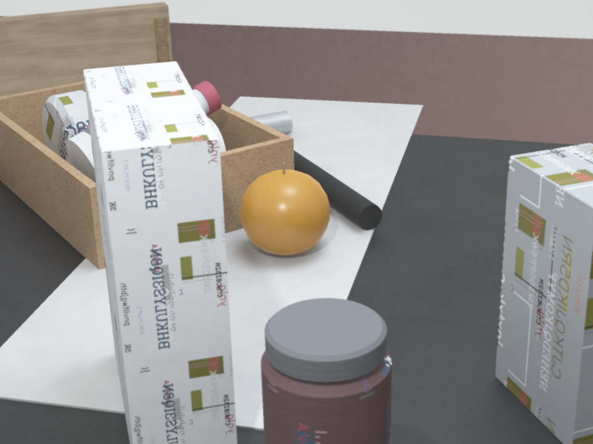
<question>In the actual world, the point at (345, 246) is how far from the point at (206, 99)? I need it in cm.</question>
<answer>19.2 cm</answer>
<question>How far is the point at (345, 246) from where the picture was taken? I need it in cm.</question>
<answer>88.7 cm</answer>
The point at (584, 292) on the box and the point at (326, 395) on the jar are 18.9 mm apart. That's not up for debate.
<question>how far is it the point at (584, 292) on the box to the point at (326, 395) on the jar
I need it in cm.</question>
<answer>About 18.9 cm, going by the photo. Is 18.9 mm a typo?</answer>
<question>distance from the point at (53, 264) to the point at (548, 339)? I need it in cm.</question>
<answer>44.5 cm</answer>
